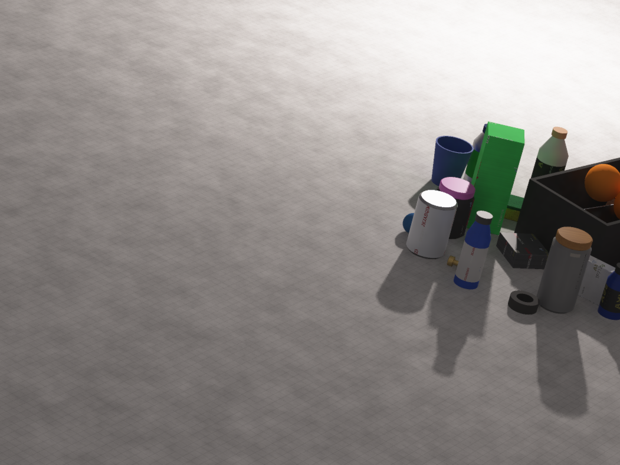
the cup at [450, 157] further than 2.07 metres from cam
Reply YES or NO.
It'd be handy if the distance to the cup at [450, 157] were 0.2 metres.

YES

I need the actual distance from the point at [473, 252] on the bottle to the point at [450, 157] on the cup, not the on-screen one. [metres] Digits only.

0.41

